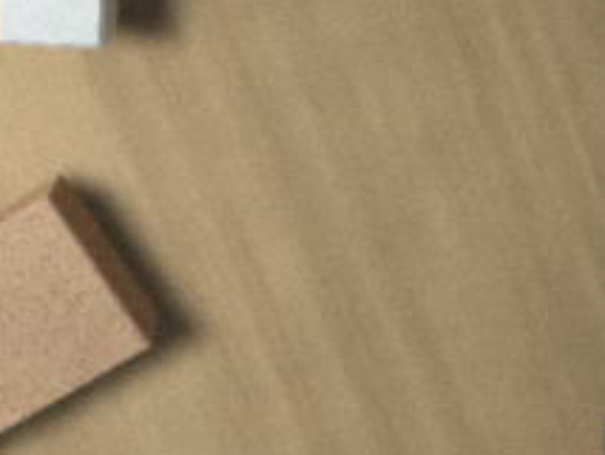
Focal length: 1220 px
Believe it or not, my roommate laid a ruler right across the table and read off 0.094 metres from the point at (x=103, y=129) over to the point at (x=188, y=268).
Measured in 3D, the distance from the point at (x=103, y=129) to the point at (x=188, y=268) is 0.094 metres.
